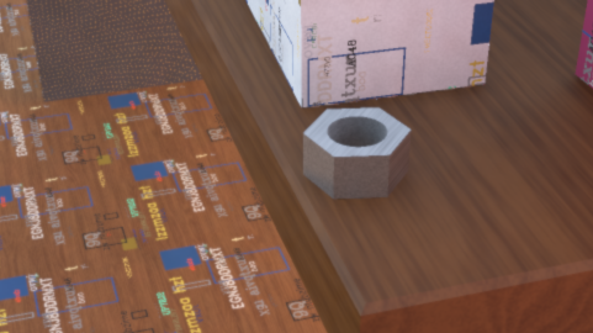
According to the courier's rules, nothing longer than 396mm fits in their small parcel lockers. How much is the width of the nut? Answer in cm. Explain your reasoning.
Depth ≈ 29.8 cm
Edge pixels: (303, 153), (408, 153)
Span in pixels = 408 − 303 = 105 px
Focal length ≈ 1080 px
True span = depth × span in pixels ÷ focal length = 29.8 × 105 ÷ 1080 = 2.9 cm
